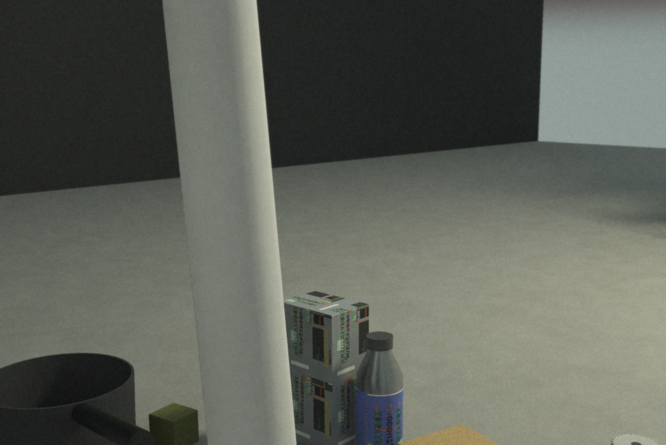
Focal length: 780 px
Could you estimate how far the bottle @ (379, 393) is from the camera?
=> Around 848 mm.
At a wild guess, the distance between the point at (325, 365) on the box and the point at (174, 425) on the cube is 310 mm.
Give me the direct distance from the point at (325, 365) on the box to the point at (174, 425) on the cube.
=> Around 191 mm.
